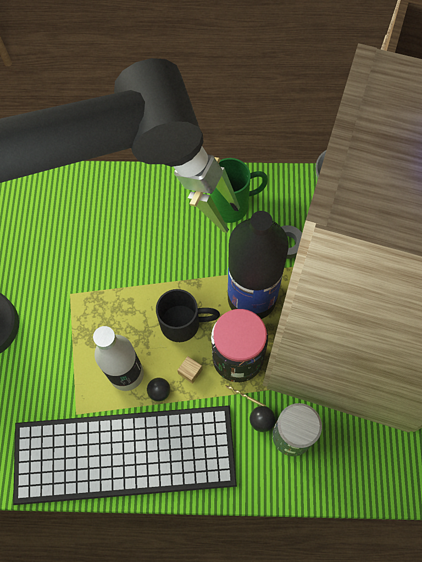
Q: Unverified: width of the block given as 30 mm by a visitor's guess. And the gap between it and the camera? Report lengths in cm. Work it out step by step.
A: Actual size ≈ 3.2 cm
Edges: (182, 364), (197, 375)
Size in the image = √((197 − 182)² + (375 − 364)²) = 19 px
Focal length ≈ 660 px
Depth = focal length × actual size / size in the image = 660 × 3.2 / 19 = 111.2 cm
